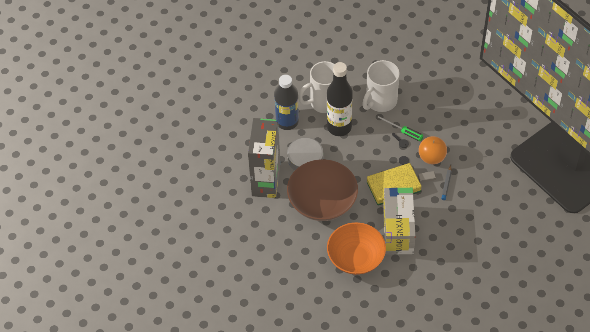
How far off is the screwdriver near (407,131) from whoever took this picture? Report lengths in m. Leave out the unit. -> 3.21
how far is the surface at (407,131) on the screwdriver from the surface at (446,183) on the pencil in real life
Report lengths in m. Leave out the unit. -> 0.17
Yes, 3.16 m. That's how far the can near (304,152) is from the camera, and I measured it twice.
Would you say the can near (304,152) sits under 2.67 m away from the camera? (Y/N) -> N
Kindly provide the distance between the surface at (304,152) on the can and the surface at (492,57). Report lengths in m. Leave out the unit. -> 0.5
